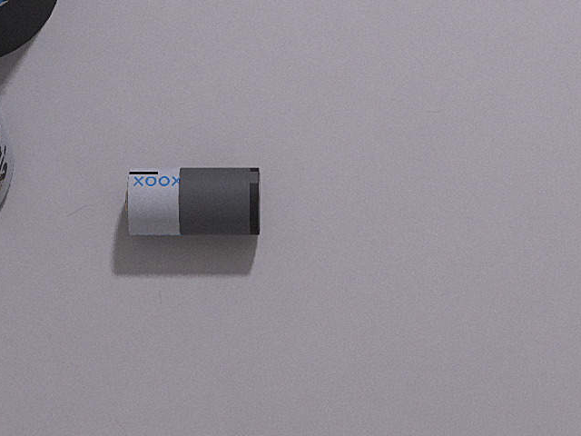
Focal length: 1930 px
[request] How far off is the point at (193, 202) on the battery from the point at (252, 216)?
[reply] Straight line: 2.3cm.
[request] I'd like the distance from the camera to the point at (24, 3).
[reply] Close to 75.5cm.
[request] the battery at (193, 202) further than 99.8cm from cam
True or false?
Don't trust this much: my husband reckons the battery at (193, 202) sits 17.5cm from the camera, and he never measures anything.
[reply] false
